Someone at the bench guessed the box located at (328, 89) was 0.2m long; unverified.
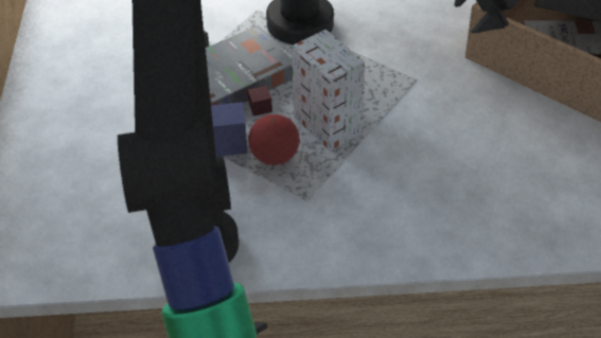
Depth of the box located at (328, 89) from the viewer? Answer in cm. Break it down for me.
True span ~ 19.4 cm
Endpoints: (327, 31), (330, 149)
Span in the image = sqrt((330 - 327)**2 + (149 - 31)**2) = 118 px
Focal length ~ 960 px
Depth = focal length * true span / span in the image = 960 * 19.4 / 118 = 157.8 cm
